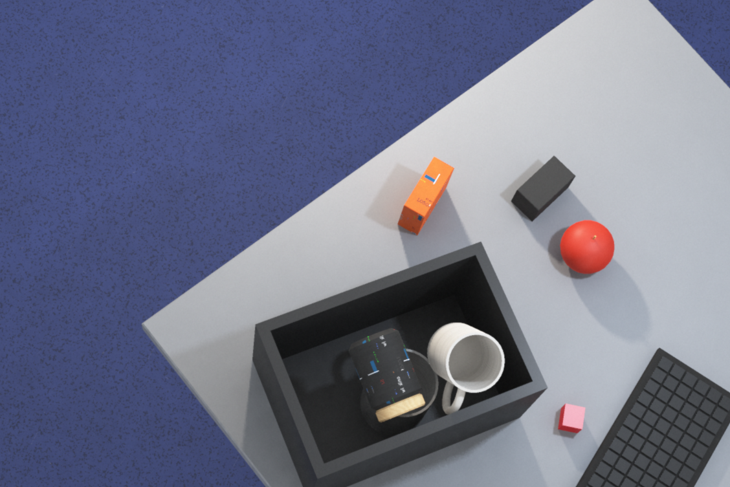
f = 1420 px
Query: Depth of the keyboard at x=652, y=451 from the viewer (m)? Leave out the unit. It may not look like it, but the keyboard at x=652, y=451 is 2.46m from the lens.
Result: 2.46
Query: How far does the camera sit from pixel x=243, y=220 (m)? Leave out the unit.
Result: 3.45
